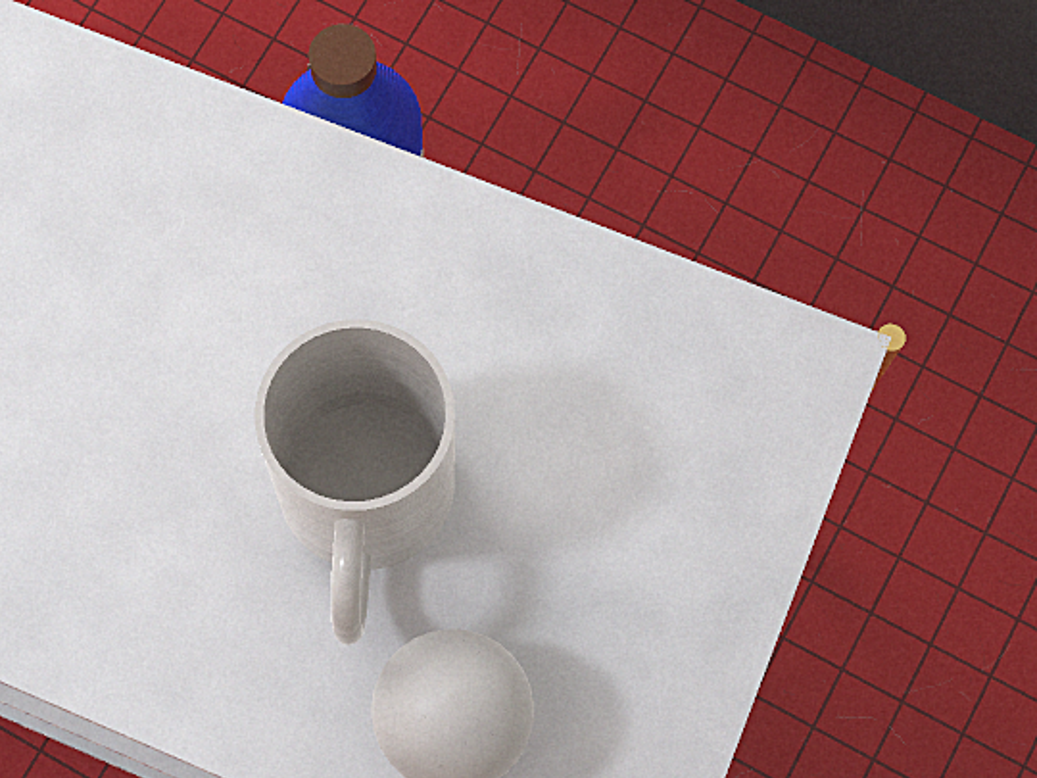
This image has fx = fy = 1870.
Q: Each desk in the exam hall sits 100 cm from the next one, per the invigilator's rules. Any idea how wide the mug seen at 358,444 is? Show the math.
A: Distance ≈ 62.7 cm
Endpoints: (282, 504), (453, 442)
Apparent span = √((453 - 282)² + (504 - 442)²) = 182 px
Actual span = distance × apparent span / focal length = 62.7 × 182 / 1870 = 6.1 cm
